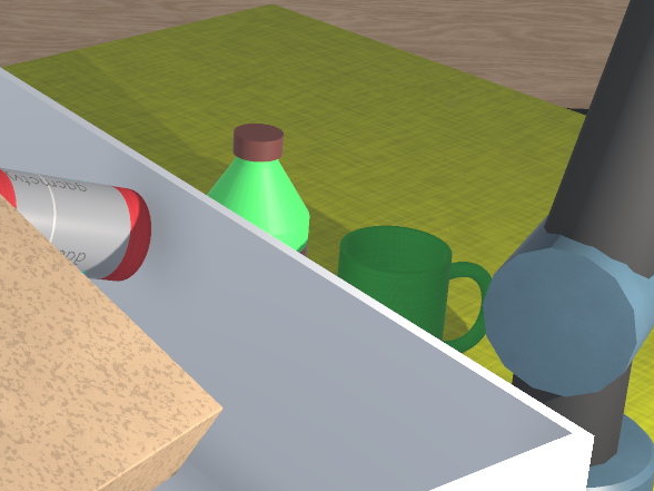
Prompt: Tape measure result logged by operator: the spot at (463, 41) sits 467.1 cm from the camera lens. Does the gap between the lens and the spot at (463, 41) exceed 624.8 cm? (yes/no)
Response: No.

